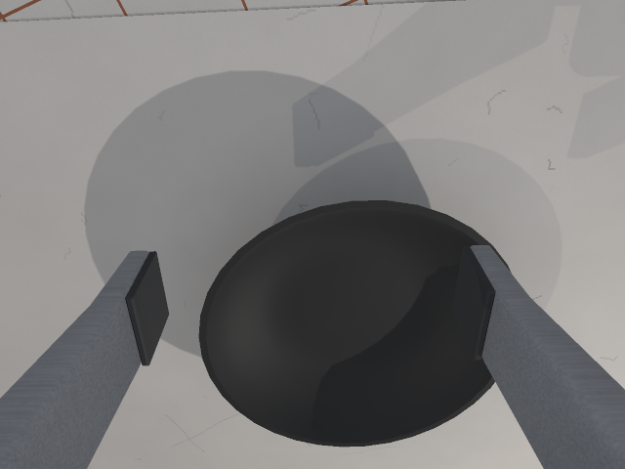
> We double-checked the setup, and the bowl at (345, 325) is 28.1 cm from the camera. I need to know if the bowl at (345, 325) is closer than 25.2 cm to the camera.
nope
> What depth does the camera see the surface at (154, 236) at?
about 25.3 cm
